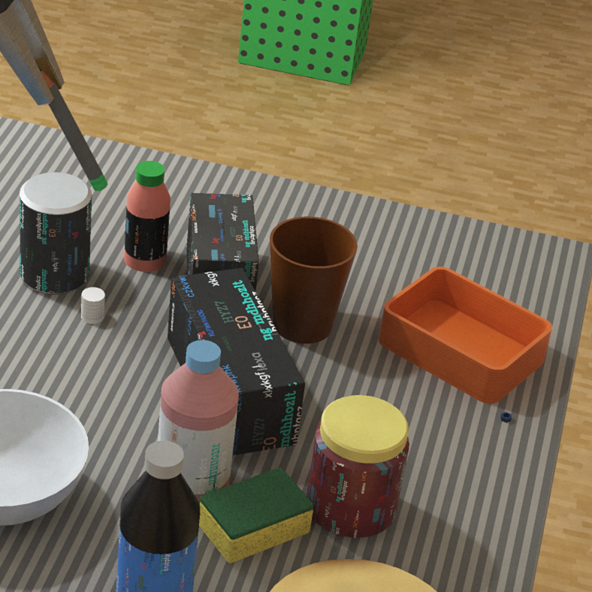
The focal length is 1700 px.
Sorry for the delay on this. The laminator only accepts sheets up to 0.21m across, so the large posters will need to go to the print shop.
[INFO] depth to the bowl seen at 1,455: 1.58m.
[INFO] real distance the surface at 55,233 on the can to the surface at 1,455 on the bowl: 0.27m.
